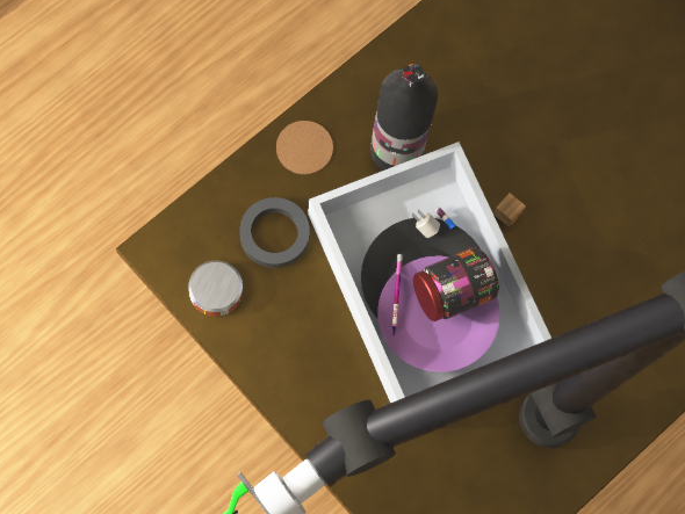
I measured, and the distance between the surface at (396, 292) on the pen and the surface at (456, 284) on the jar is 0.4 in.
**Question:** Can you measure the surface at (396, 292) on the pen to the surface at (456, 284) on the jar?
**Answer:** Roughly 0.4 feet. The 0.4 in figure must have the wrong number or unit.

